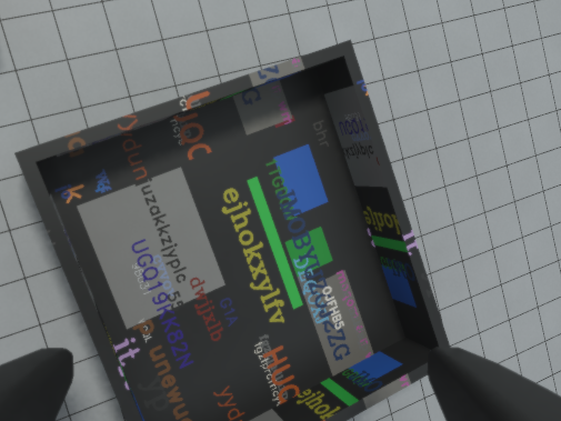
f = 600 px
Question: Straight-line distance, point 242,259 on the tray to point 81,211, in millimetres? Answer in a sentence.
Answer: Between point 242,259 on the tray and point 81,211, the distance is 50 mm.

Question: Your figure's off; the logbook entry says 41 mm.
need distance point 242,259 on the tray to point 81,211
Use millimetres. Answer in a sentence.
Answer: From point 242,259 on the tray to point 81,211 it is 41 mm.

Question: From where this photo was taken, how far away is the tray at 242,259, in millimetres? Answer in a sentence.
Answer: In camera coordinates, the tray at 242,259 has a depth of 154 mm.

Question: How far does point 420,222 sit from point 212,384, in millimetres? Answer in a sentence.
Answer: As the crow flies, point 212,384 to point 420,222 is 73 mm.

